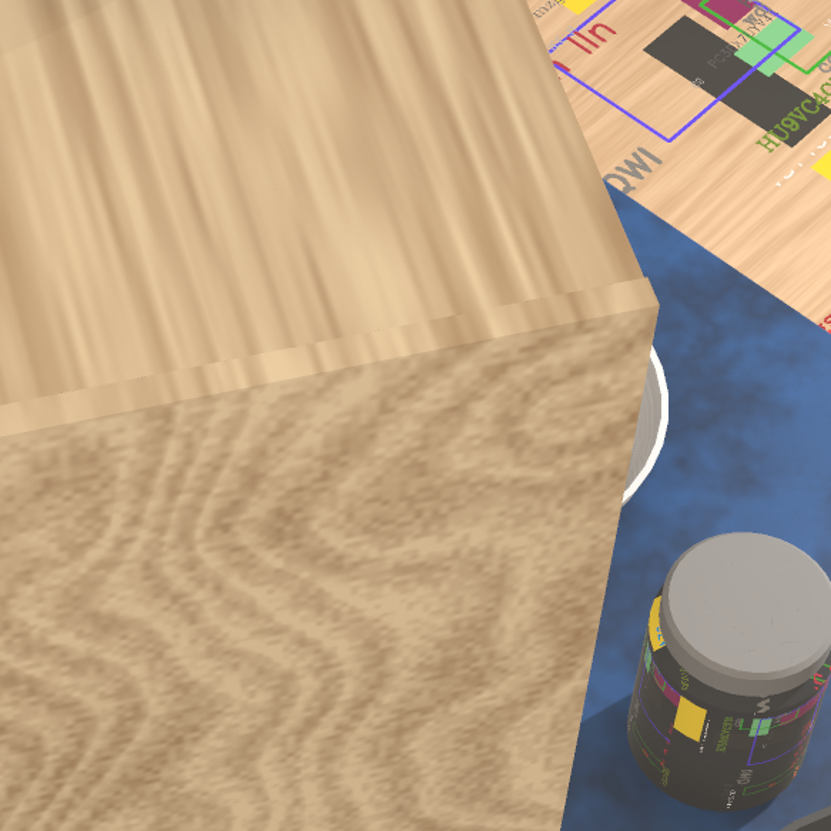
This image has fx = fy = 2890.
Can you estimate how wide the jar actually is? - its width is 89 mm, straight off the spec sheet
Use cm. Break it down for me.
Physical size ≈ 8.9 cm (as stated)
Answer: 8.9 cm
